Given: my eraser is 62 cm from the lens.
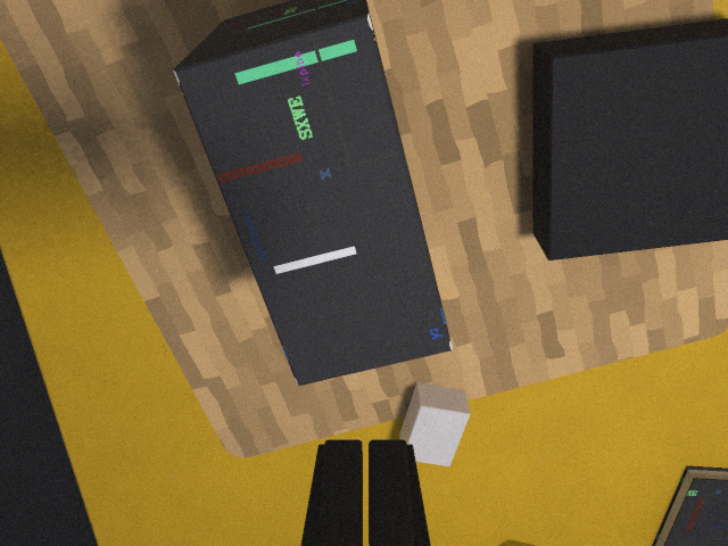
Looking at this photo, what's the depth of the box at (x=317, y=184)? The box at (x=317, y=184) sits about 22 cm away.
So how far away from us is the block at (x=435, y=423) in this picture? 36 cm from the camera.
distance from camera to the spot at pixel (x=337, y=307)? Somewhere near 24 cm.
